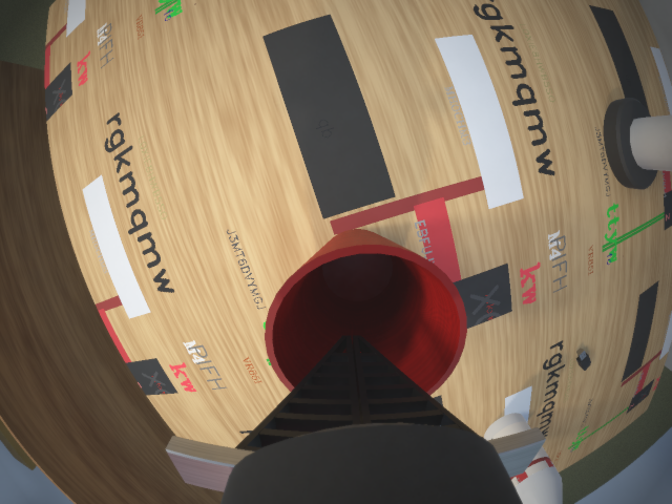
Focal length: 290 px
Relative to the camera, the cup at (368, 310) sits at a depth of 193 millimeters.
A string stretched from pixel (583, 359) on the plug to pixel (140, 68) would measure 508 millimeters.
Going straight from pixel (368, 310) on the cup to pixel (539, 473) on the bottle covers 226 millimeters.
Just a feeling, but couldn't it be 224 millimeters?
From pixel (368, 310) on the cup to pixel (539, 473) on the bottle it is 226 millimeters.
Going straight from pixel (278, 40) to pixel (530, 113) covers 197 millimeters.
